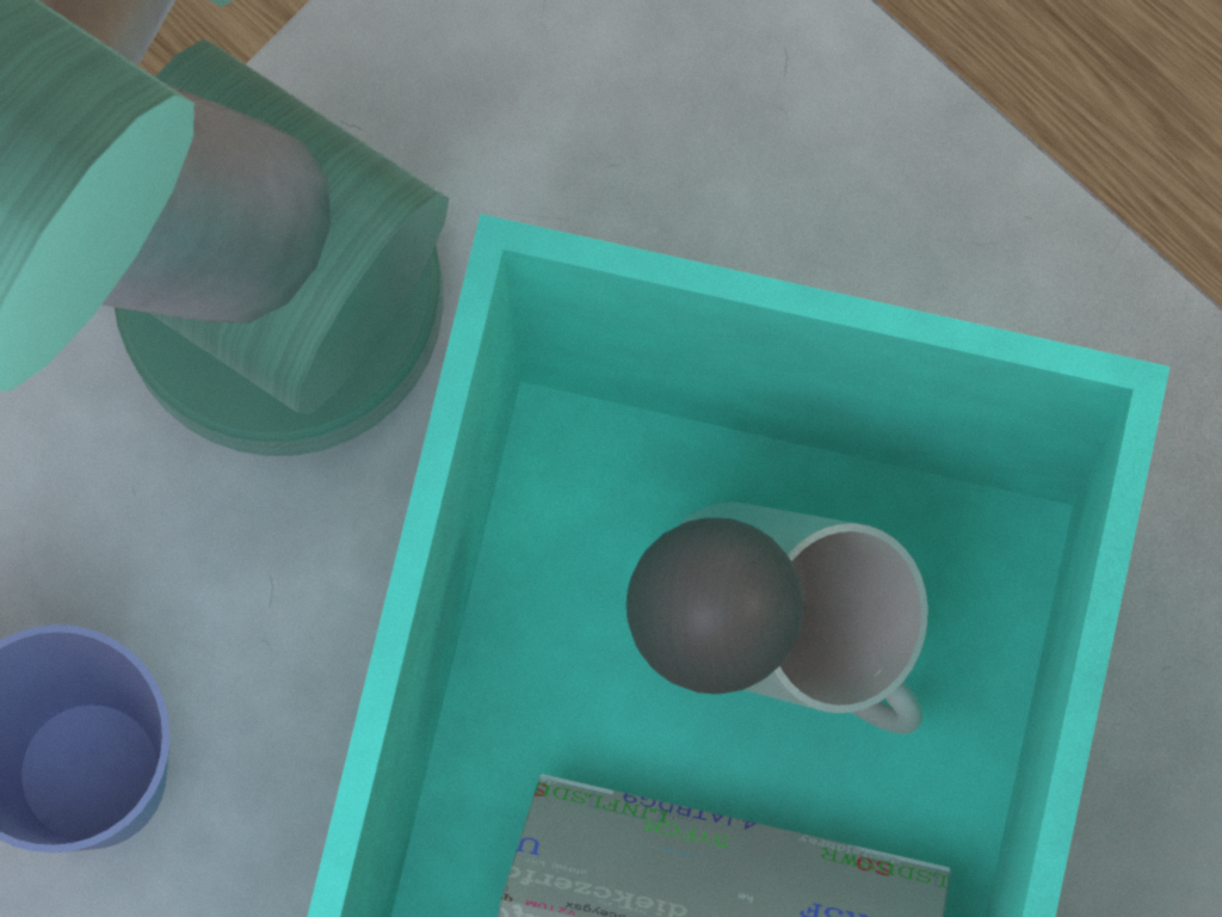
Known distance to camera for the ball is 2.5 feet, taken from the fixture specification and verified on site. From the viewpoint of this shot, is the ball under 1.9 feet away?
No.
